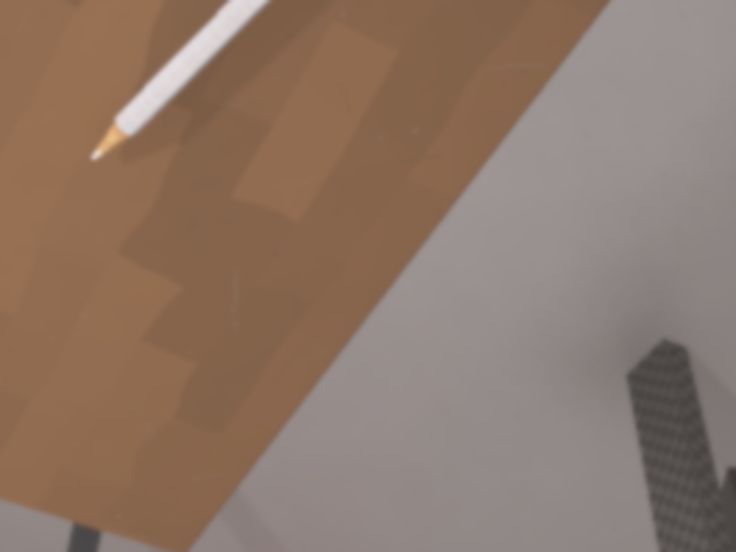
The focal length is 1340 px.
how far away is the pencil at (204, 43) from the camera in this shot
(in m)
0.517 m
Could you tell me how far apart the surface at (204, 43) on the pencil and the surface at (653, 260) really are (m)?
1.44 m
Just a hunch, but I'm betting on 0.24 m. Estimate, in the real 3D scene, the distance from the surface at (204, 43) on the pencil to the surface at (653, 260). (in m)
1.44 m
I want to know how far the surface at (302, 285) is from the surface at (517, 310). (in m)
1.351 m
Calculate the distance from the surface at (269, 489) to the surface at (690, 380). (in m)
0.724 m
